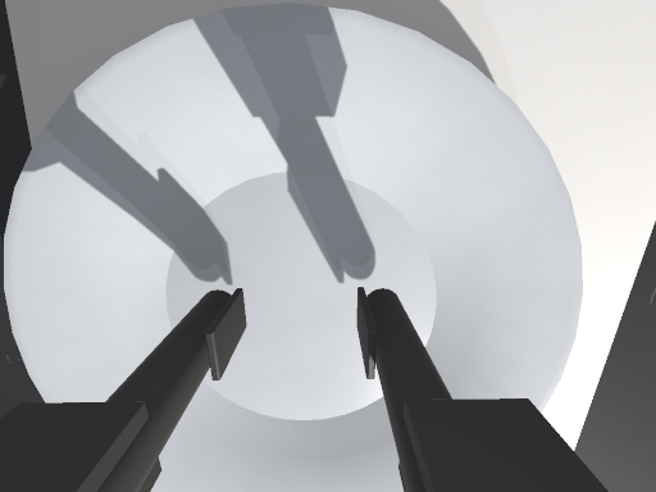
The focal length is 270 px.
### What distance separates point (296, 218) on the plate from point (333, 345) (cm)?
5.6

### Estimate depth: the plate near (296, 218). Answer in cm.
10.4

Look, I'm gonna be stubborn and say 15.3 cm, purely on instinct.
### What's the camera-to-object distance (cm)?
10.4

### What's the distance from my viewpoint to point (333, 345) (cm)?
11.7

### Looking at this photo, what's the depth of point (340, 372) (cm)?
12

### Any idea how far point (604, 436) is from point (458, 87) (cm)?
18

